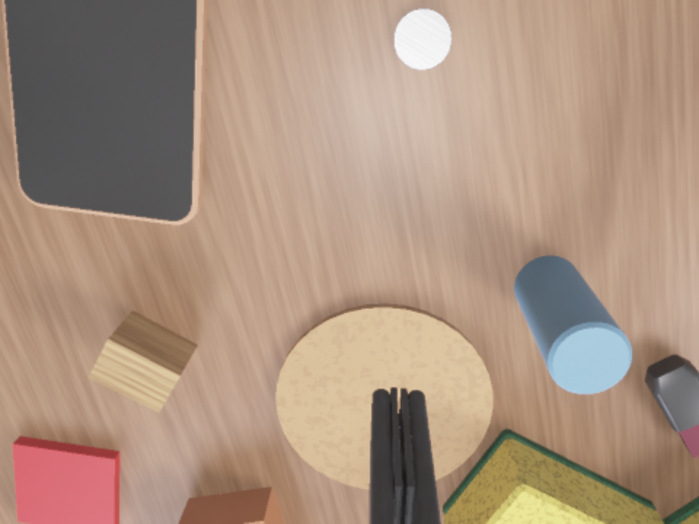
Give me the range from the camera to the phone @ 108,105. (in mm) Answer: About 232 mm.
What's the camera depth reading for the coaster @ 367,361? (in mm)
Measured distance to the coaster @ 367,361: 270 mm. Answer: 270 mm.
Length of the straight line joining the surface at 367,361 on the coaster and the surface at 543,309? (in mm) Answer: About 85 mm.
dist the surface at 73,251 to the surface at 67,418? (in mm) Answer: About 86 mm.
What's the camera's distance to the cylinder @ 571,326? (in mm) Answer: About 197 mm.
